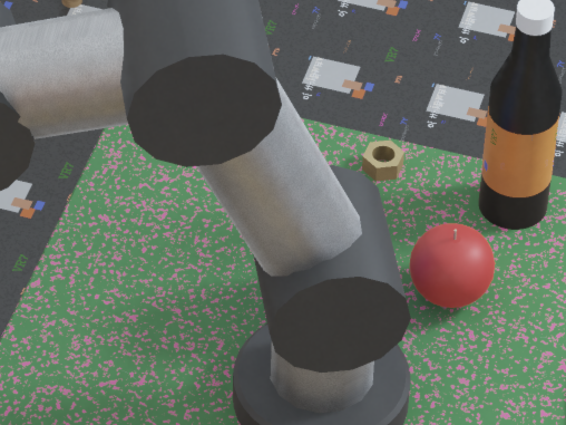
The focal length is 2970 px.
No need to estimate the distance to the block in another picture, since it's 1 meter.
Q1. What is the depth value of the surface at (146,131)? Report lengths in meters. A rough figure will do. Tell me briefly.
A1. The depth at the surface at (146,131) is 2.1 meters.

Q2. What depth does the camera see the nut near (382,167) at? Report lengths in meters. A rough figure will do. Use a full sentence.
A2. In camera coordinates, the nut near (382,167) has a depth of 2.6 meters.

